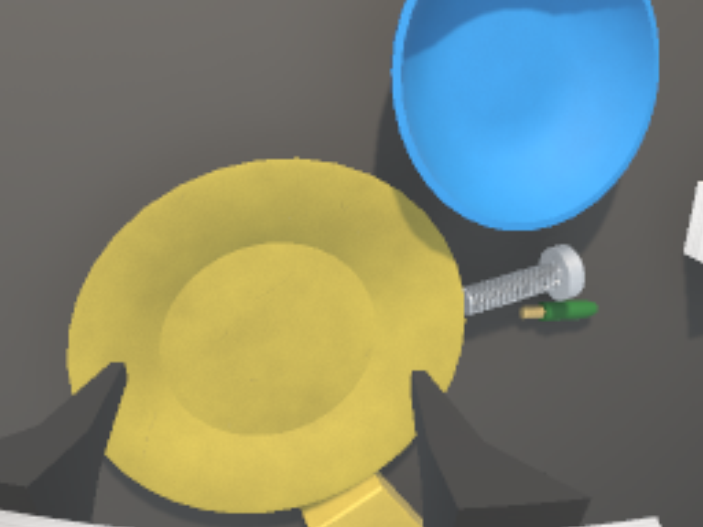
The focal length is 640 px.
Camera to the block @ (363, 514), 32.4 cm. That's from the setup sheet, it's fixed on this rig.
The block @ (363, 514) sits 32.4 cm from the camera.
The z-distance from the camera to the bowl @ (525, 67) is 28.2 cm.
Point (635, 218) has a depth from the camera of 34.7 cm.
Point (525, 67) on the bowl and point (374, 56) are 7.4 cm apart.
